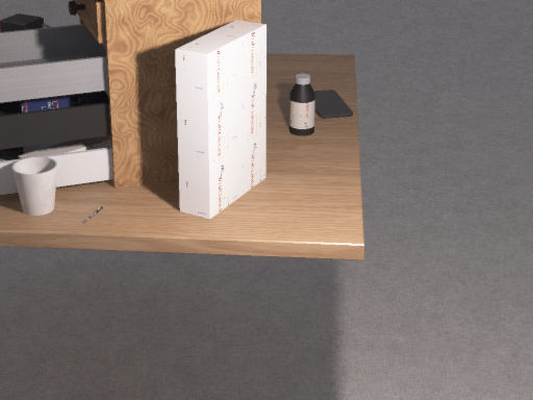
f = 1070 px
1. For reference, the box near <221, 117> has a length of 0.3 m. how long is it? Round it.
0.3 m.
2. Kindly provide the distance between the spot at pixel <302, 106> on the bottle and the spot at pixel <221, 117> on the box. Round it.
About 0.4 m.
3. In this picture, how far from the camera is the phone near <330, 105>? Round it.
About 2.2 m.
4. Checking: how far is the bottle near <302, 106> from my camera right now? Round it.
About 2 m.
